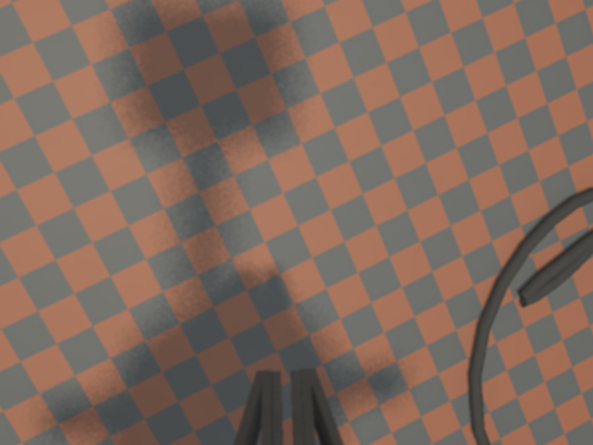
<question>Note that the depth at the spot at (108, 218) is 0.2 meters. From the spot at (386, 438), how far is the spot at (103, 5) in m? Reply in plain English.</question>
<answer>0.177 meters</answer>
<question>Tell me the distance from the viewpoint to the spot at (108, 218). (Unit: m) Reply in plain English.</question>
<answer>Using the given value, 0.2 meters.</answer>
